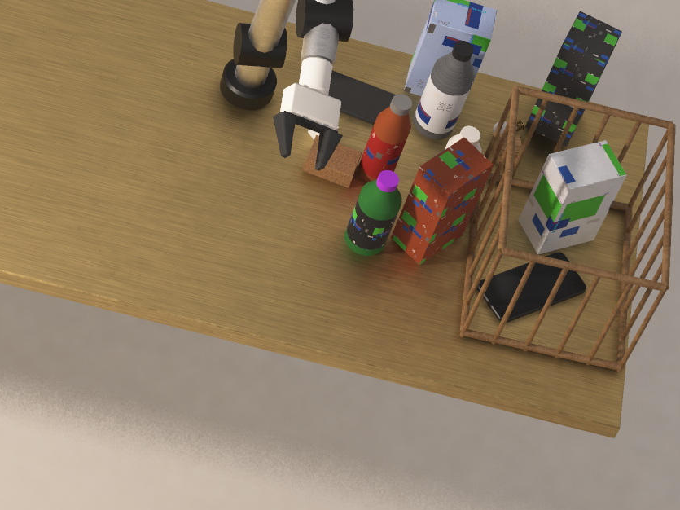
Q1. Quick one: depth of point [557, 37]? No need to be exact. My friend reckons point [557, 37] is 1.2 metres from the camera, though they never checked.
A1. Roughly 5.4 metres from the viewpoint.

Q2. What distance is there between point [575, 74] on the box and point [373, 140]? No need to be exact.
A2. Approximately 0.3 metres.

